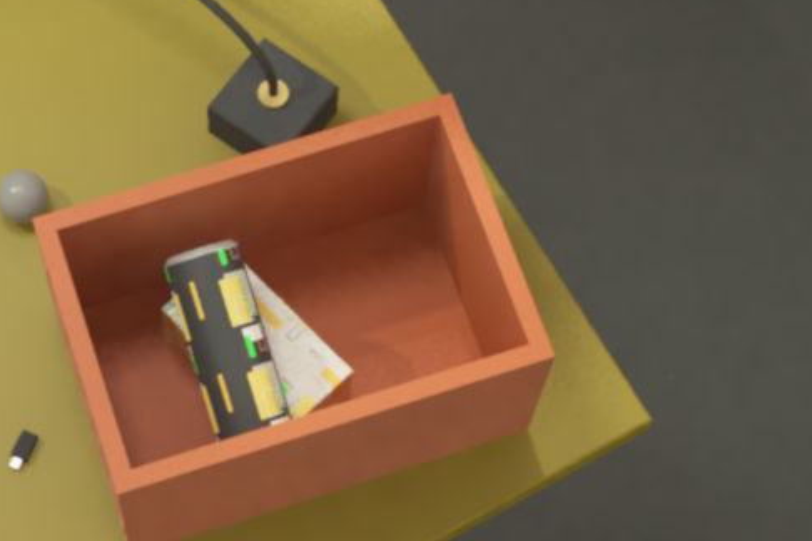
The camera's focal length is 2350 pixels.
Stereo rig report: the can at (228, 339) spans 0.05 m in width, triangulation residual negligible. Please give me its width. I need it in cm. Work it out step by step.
Real size ≈ 5.0 cm (your figure)
Answer: 5.0 cm
